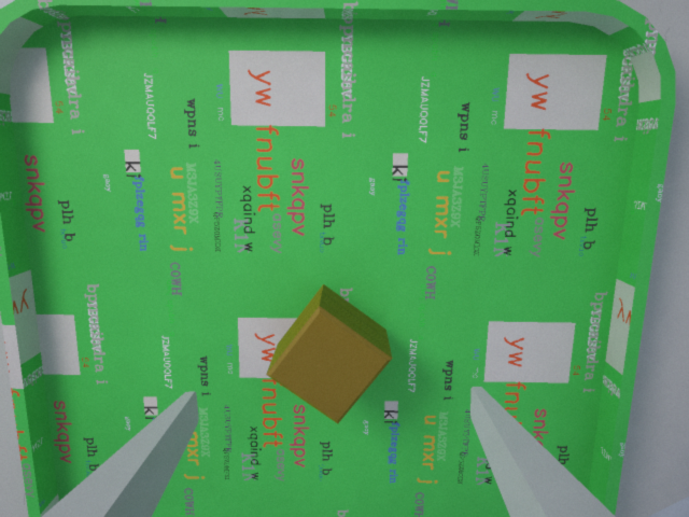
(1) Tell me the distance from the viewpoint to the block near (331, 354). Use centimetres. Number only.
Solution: 17.6
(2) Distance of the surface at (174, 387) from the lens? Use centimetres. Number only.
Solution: 21.4
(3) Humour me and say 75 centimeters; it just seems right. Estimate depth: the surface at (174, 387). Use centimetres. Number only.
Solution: 21.4
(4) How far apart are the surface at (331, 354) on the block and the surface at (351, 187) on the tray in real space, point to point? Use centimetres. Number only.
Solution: 6.6
